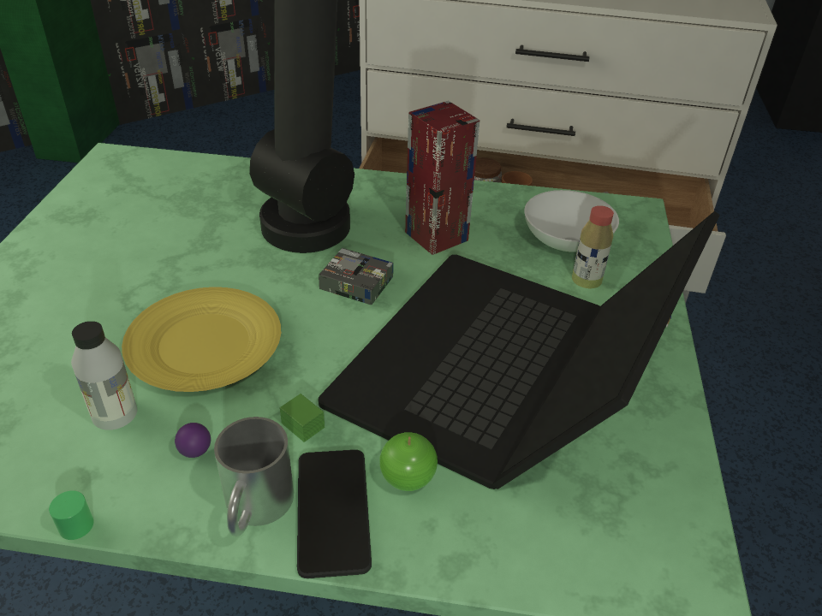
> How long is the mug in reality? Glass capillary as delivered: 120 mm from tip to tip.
107 mm.
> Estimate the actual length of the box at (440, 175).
215 mm.
